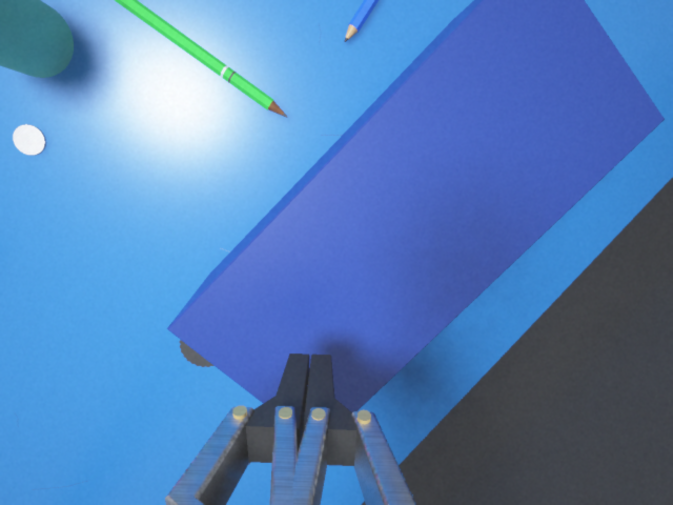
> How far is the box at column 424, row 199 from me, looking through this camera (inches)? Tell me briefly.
7.4 inches or so.
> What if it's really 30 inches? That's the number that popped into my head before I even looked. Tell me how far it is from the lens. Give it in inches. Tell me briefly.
7.4 inches from the camera.
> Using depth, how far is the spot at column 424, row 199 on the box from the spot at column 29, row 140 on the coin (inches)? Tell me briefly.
About 10.1 inches.
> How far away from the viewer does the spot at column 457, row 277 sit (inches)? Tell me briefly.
Roughly 7.8 inches.
